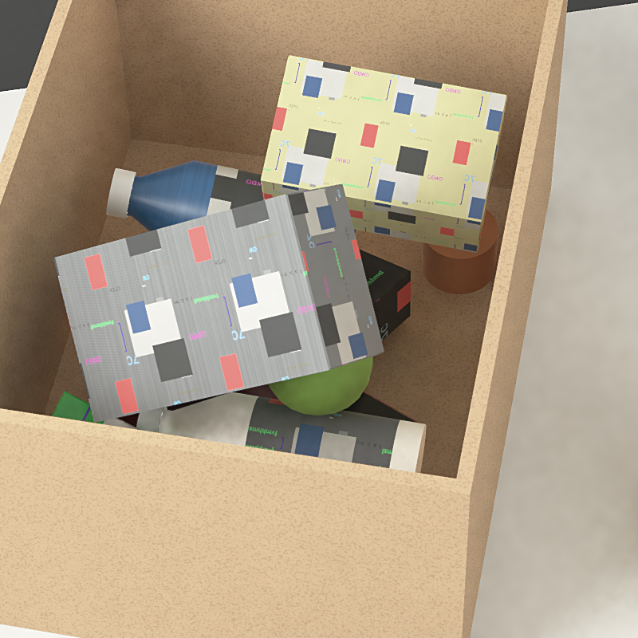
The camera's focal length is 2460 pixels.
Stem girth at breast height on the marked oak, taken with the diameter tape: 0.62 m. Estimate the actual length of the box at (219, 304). Around 0.17 m.
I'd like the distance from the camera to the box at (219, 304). Around 1.34 m.
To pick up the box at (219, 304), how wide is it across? Around 0.1 m.
